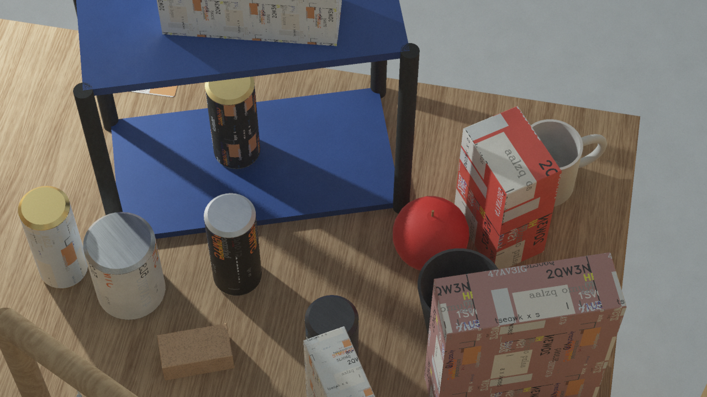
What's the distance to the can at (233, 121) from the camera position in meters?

1.63m

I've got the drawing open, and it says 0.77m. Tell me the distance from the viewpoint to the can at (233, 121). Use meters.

0.77m

